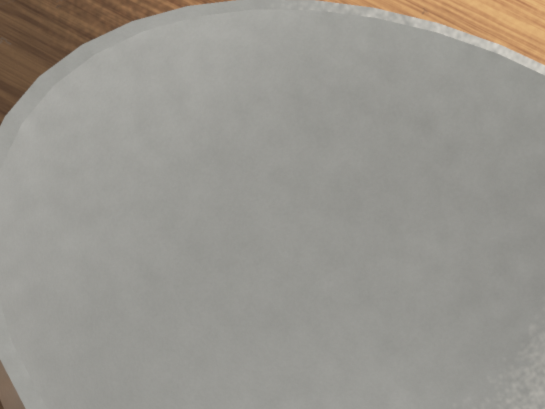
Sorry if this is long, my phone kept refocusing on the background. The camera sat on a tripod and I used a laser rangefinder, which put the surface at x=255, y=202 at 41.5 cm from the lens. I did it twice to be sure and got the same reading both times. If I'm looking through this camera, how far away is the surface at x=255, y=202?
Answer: 41.5 cm.
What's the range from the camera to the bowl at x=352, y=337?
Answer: 41.7 cm.
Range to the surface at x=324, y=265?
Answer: 42.1 cm.
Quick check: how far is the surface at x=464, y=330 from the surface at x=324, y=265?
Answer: 3.4 cm.
